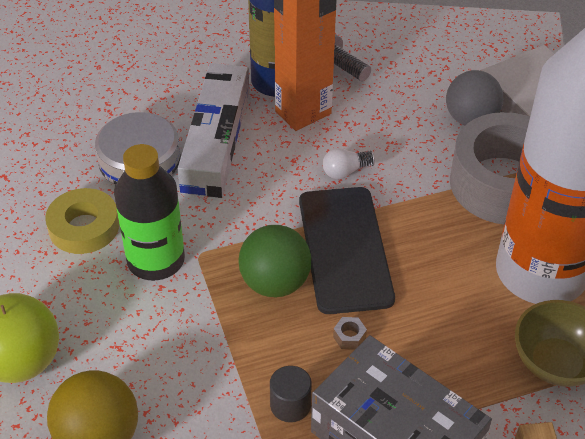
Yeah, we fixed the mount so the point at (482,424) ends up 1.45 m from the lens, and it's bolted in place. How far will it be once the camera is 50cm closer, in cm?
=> 95cm.
